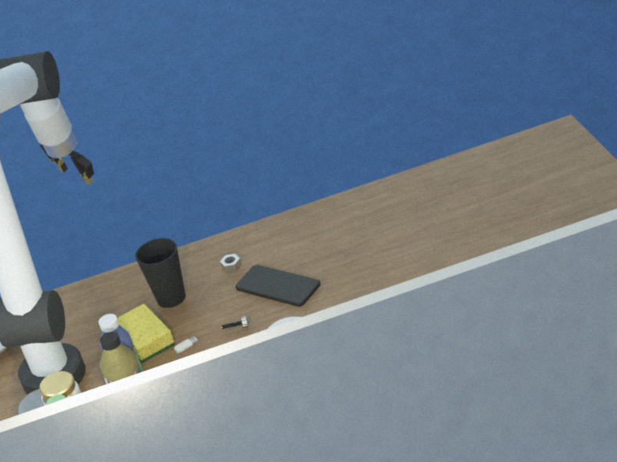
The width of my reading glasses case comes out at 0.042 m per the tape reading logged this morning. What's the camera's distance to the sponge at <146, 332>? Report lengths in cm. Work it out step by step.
True size ≈ 6.0 cm
Opposite edges: (131, 339), (162, 322)
Apparent size = √((162 − 131)² + (339 − 322)²) = 35 px
Focal length ≈ 1290 px
Distance from the camera = focal length × true size / apparent size = 1290 × 6.0 / 35 = 221.1 cm
